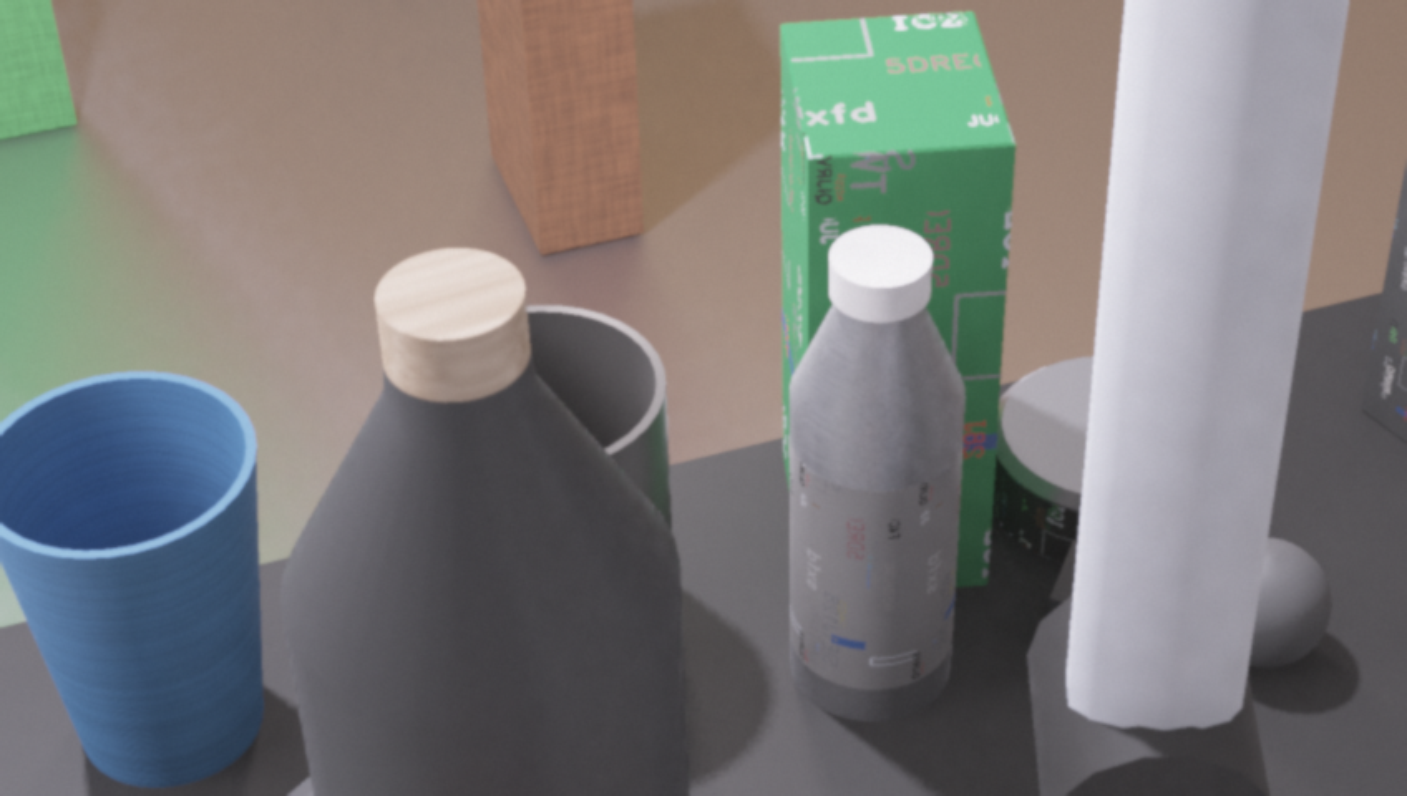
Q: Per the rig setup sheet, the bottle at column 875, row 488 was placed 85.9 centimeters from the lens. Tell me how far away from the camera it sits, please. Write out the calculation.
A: Depth = 85.9 cm (from the question)
Answer: 85.9 cm
